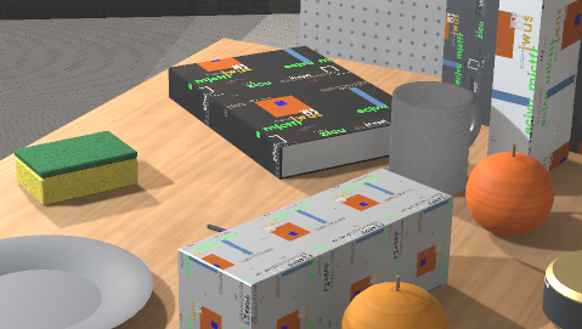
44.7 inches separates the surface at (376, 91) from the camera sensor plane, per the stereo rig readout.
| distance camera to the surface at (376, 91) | 44.7 inches |
